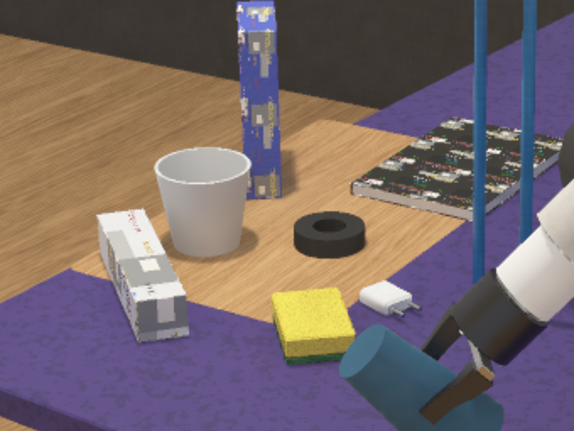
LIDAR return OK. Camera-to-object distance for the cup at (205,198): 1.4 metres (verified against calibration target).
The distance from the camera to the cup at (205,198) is 1.4 metres.
